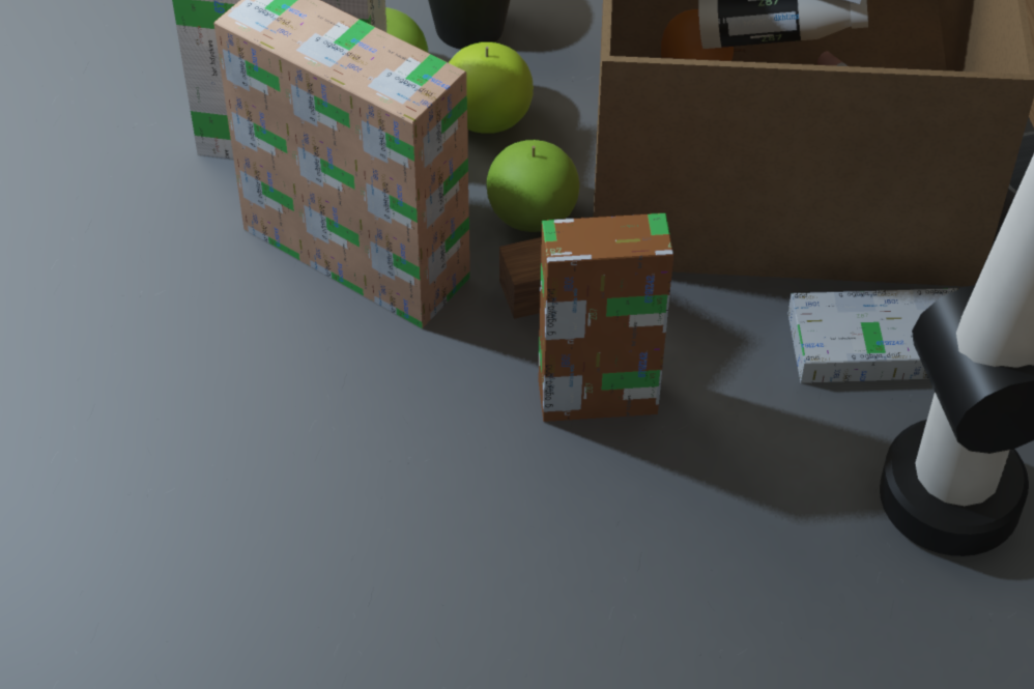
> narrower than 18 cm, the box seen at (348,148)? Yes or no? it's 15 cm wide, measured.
Yes
